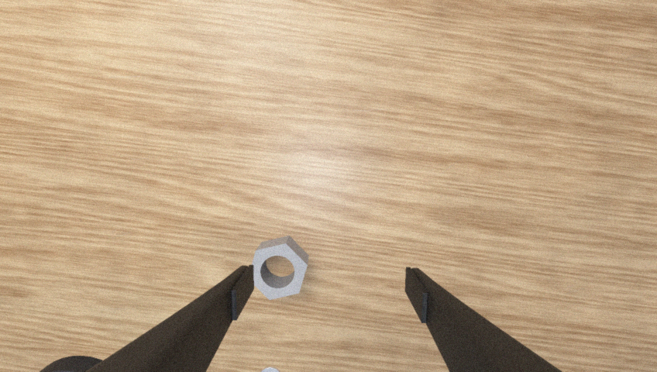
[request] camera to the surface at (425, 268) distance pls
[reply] ~24.2 cm
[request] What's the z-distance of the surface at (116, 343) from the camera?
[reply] ~24.8 cm
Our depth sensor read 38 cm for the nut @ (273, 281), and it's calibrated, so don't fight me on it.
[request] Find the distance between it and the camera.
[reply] 38 cm
